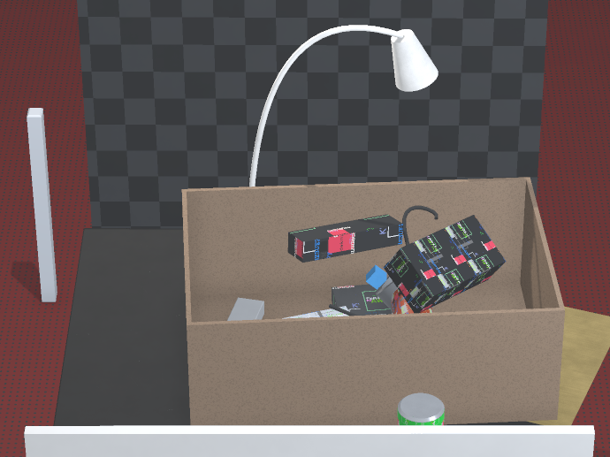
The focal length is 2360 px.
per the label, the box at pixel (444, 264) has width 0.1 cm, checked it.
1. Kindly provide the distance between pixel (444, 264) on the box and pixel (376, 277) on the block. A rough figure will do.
About 0.2 m
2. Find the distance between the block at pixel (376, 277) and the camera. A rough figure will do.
About 4.1 m
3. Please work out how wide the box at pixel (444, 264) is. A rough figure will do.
It looks closer to 0.1 m, so I'd double-check that 0.1 cm.
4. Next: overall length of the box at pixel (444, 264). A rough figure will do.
About 0.2 m
